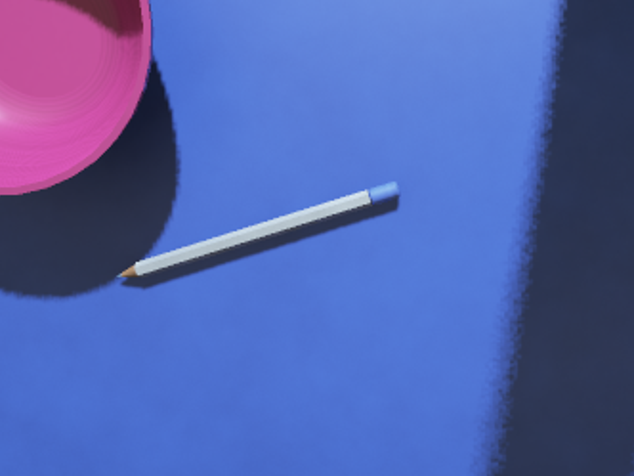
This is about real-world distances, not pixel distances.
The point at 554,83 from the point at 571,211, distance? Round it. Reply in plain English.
In the real scene, the point at 554,83 and the point at 571,211 are separated by 6 centimeters, point to point.
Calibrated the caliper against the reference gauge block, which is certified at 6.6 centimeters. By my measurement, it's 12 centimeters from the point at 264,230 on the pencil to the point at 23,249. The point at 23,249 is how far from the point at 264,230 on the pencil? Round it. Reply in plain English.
A straight line from the point at 264,230 on the pencil to the point at 23,249 would be 12 centimeters long.
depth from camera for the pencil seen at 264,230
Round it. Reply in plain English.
The depth at the pencil seen at 264,230 is 29 centimeters.
